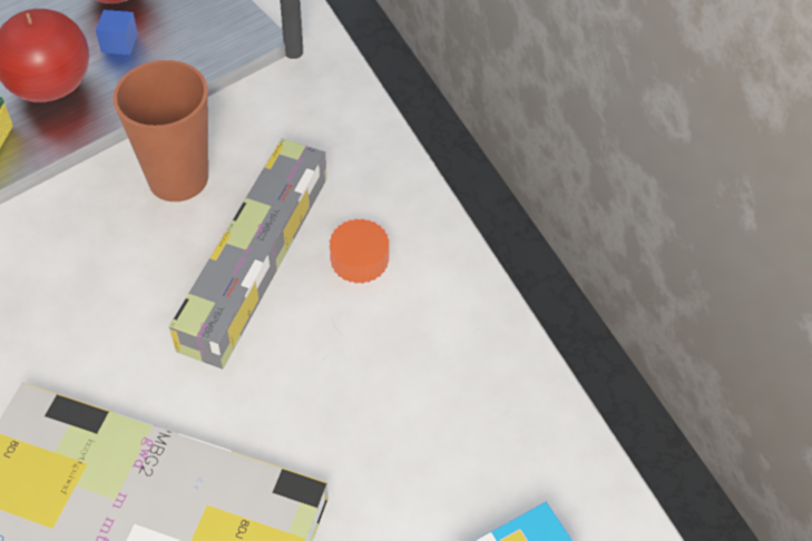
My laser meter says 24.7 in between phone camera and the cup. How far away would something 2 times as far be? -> 49.4 in
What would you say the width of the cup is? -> 1.8 in
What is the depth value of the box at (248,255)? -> 24.2 in
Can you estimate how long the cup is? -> 3.3 in
